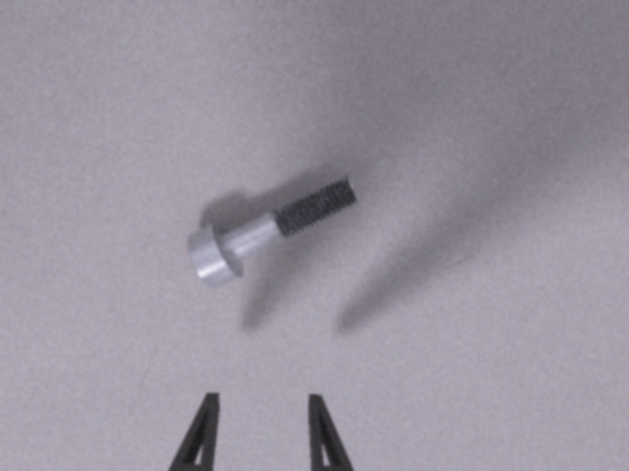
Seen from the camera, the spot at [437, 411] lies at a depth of 0.18 m.
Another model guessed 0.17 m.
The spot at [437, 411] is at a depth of 0.18 m.
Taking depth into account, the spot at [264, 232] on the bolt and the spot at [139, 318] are 0.05 m apart.
